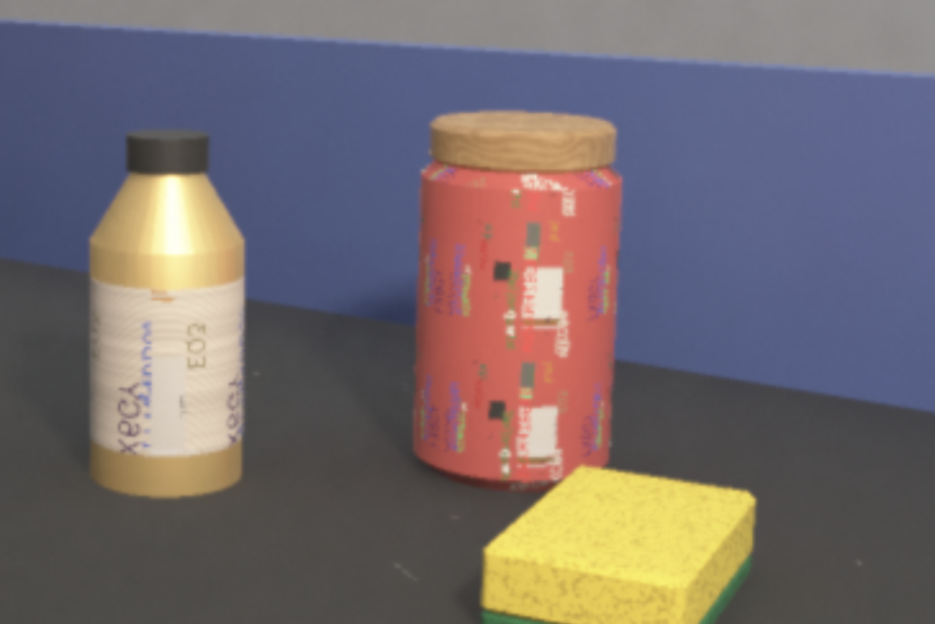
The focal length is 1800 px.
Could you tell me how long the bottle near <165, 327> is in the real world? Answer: 5.1 inches.
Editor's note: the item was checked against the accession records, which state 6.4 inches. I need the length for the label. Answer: 6.4 inches.
